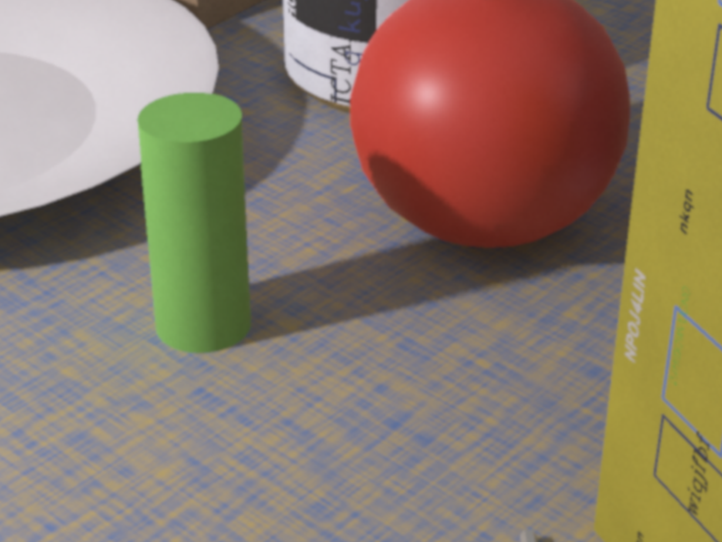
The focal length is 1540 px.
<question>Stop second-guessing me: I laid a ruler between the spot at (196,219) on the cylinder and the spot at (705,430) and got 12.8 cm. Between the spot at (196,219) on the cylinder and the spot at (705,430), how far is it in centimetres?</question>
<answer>12.8 cm.</answer>
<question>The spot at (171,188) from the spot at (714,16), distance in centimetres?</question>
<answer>Approximately 14.2 cm.</answer>
